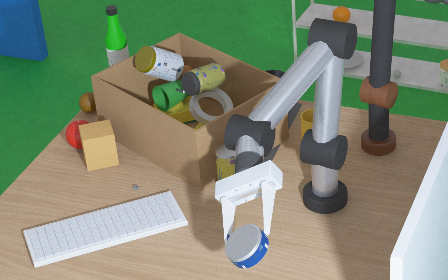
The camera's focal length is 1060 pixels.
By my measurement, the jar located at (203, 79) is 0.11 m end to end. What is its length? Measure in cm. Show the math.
True size = 11.0 cm (as stated)
Answer: 11.0 cm
